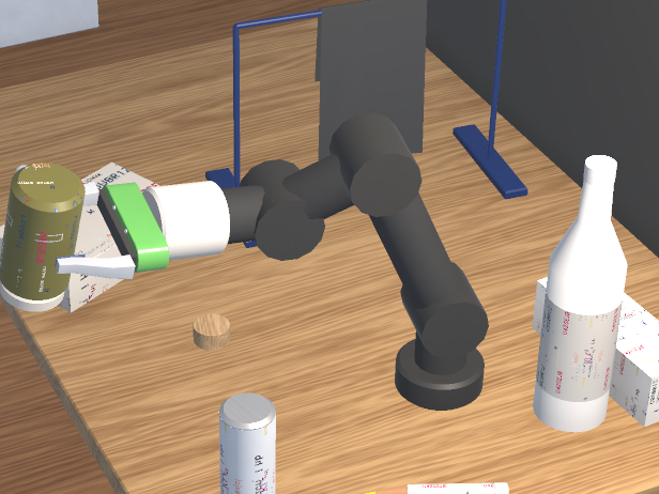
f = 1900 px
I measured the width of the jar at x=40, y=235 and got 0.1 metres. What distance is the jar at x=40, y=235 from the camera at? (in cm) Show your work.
Real size = 10.0 cm (as stated)
Edge pixels: (5, 231), (75, 243)
Size in pixels = √((75 − 5)² + (243 − 231)²) = 71 px
Depth = focal length × real size ÷ size in pixels = 1900 × 10.0 ÷ 71 = 267.6 cm
